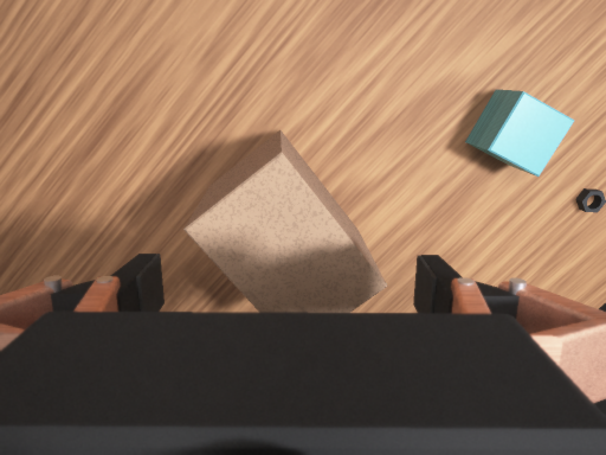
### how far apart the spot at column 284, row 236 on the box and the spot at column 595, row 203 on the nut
20.3cm.

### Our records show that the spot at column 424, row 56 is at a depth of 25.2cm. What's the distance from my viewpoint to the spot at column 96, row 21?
23.8cm.

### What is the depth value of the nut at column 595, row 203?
28cm.

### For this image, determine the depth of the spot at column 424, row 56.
25.2cm.

